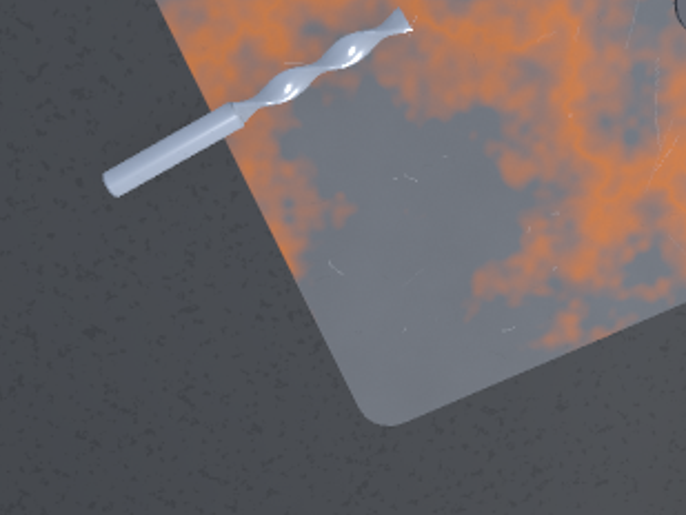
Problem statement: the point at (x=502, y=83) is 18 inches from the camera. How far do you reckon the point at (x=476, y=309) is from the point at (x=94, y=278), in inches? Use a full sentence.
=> The direct distance between the point at (x=476, y=309) and the point at (x=94, y=278) works out to 6.8 inches.
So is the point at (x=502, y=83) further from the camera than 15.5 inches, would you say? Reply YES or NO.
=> YES
